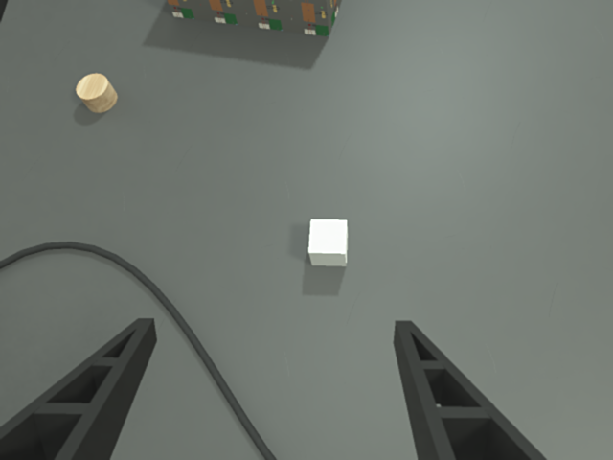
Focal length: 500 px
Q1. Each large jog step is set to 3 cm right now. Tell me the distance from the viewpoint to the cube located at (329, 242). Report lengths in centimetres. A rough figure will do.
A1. 41

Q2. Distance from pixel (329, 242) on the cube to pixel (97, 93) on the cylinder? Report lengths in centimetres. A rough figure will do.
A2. 30

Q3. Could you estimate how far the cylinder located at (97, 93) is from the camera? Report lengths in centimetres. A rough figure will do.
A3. 52

